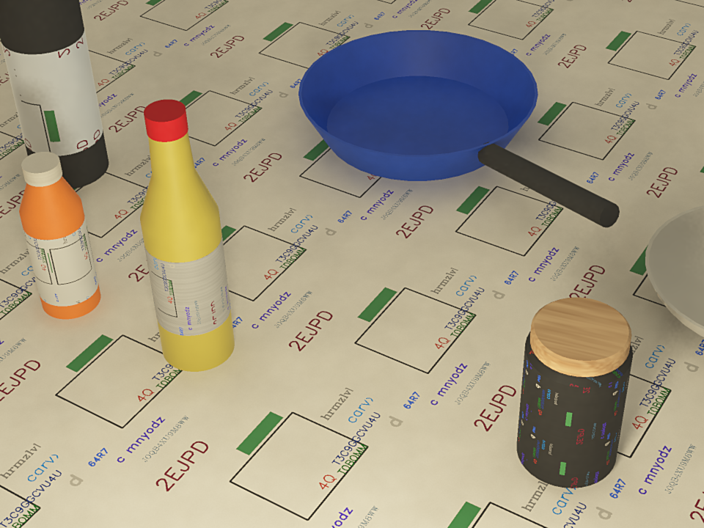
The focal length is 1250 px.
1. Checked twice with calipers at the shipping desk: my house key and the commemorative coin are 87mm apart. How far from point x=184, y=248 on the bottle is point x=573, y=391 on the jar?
306mm
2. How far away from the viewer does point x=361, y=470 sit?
927mm
